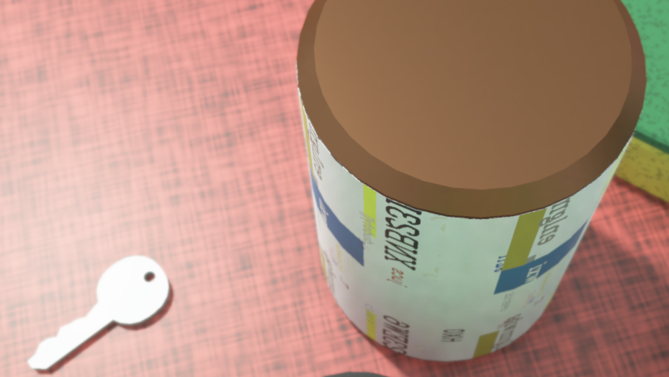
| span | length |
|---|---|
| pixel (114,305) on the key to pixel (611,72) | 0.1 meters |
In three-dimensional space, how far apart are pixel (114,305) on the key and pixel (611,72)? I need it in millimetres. 100
